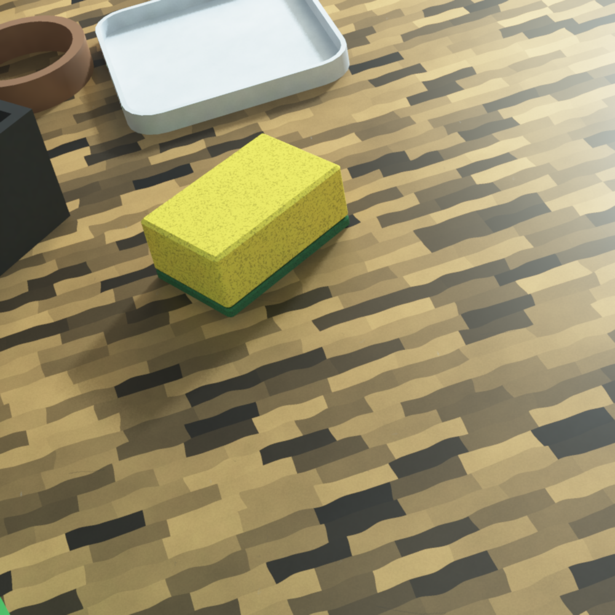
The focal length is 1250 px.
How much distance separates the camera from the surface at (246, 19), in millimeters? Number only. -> 871
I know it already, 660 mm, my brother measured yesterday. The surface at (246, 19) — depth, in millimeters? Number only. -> 660
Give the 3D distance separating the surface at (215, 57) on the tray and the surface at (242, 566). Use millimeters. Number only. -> 318
